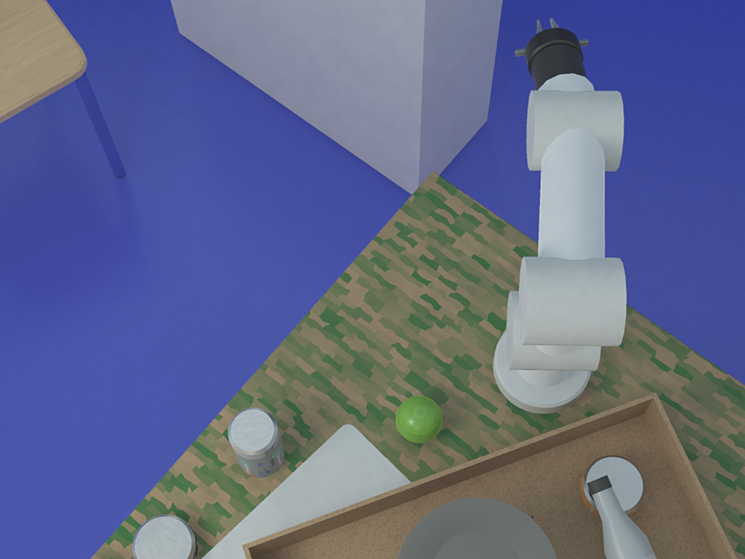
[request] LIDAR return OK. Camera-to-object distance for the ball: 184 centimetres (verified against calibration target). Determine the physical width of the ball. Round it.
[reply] 7 centimetres
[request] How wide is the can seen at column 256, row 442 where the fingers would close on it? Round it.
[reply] 7 centimetres
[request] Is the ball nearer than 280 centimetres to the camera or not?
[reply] Yes.
